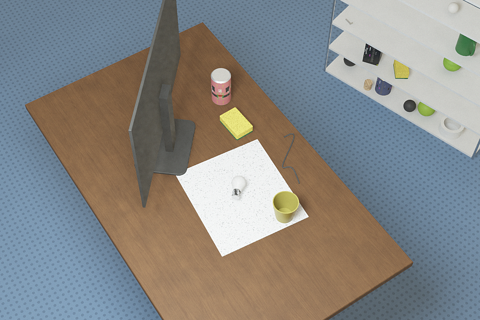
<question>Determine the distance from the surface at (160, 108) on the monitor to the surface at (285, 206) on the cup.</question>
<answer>0.48 m</answer>
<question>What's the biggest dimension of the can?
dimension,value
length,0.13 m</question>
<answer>0.13 m</answer>
